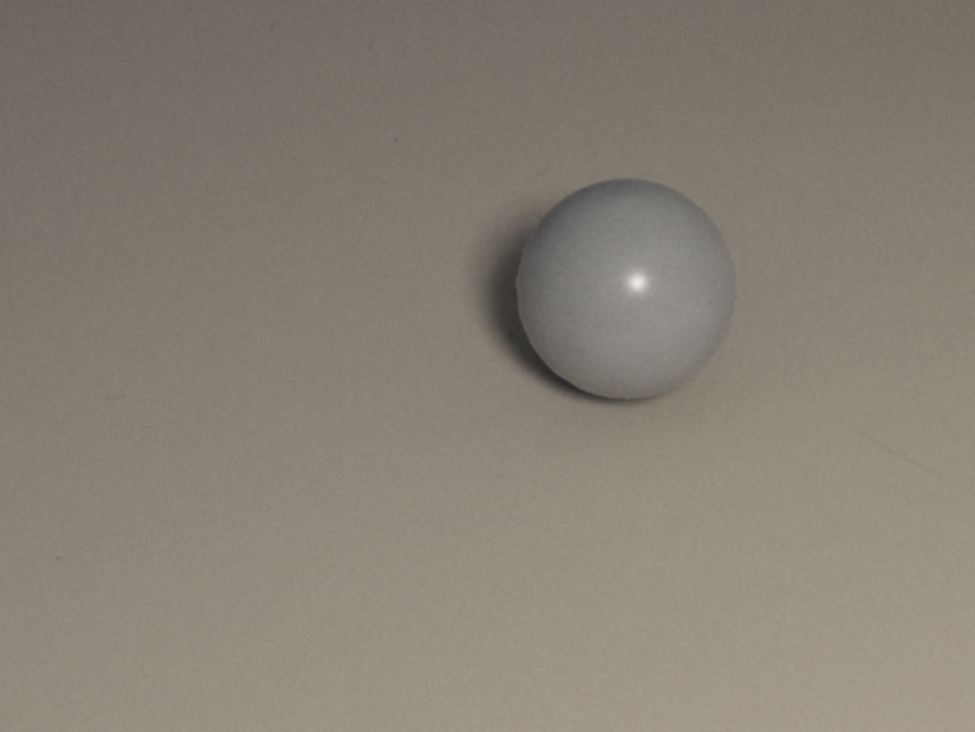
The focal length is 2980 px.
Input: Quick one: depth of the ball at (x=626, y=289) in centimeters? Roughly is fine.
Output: It's about 56 centimeters away.
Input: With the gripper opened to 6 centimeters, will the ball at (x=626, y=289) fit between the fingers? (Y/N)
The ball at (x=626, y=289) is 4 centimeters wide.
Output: Y
